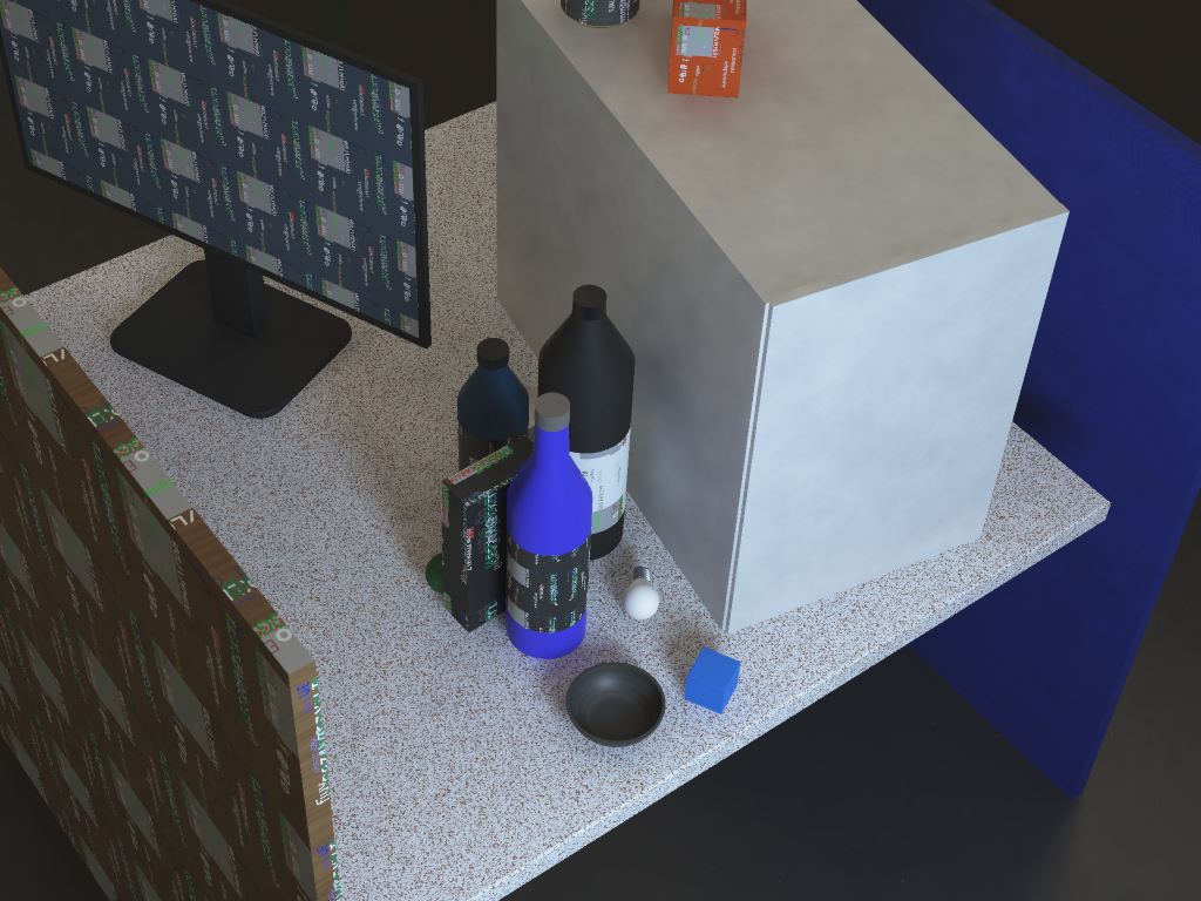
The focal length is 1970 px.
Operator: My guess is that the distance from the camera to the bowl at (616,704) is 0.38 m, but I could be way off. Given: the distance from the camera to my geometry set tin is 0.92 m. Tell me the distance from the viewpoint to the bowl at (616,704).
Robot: It's 1.81 m away.
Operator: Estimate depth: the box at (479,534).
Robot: The box at (479,534) sits about 1.78 m away.
